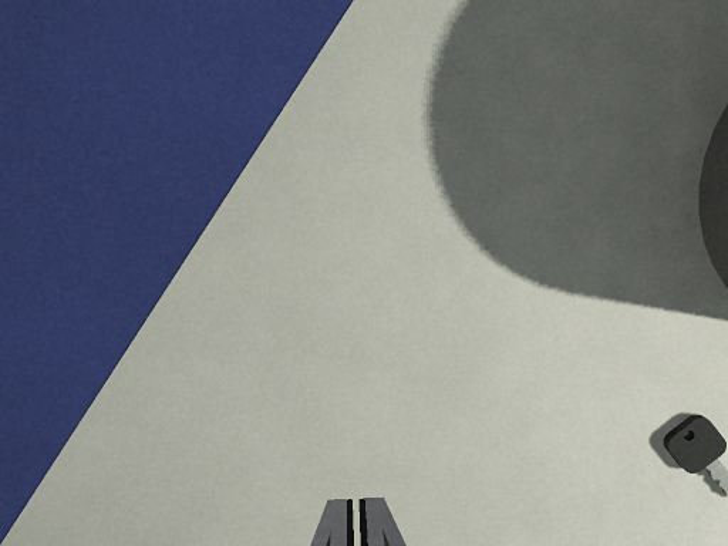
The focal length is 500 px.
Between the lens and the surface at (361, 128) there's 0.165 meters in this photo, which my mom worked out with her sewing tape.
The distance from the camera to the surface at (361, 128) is 0.165 meters.
